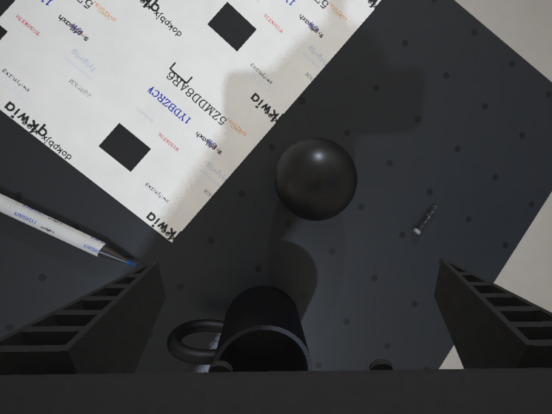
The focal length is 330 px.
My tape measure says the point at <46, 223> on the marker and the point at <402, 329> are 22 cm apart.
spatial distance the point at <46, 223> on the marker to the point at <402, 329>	22 cm.
